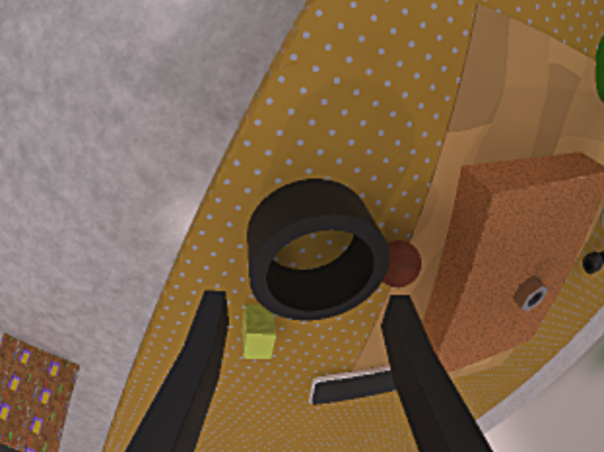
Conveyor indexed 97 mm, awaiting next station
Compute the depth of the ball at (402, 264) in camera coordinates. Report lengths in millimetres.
263 mm or so.

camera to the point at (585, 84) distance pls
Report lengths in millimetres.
Roughly 235 mm.

